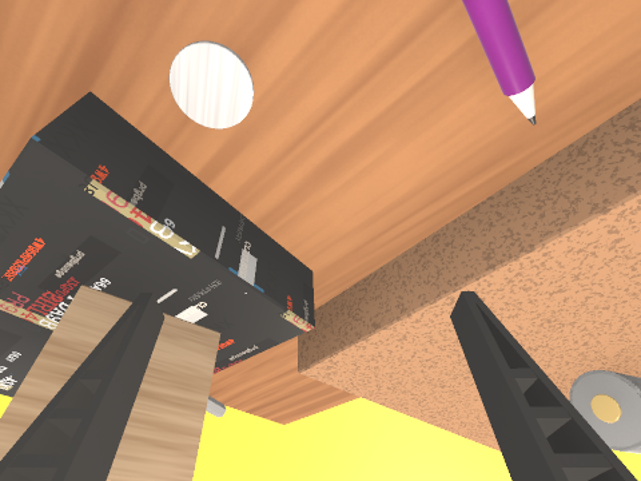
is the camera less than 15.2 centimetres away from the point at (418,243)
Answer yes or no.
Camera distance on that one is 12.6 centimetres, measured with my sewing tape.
yes

